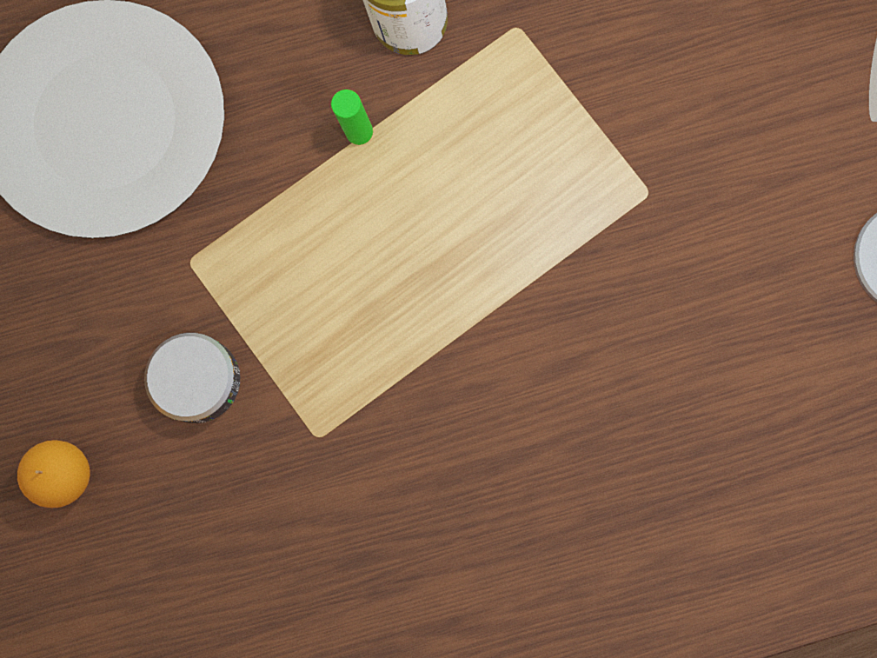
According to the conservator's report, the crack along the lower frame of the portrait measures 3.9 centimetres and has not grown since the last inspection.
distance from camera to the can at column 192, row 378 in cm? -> 117.8 centimetres
